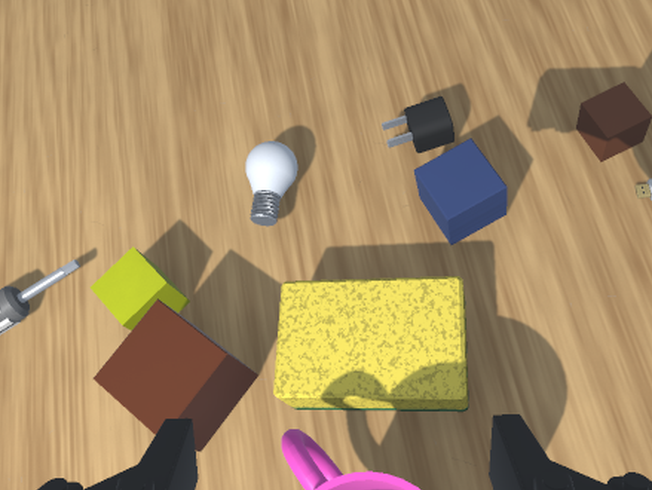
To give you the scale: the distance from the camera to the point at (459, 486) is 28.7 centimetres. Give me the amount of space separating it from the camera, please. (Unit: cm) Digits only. 28.7
